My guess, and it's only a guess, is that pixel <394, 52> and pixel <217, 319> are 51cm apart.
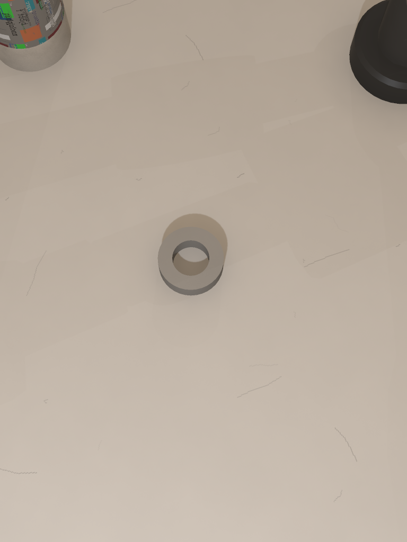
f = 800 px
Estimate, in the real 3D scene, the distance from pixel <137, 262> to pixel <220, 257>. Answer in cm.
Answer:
8cm
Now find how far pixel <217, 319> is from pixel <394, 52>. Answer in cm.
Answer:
29cm
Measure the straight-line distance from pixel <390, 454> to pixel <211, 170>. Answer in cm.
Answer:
29cm
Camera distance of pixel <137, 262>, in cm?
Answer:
71cm
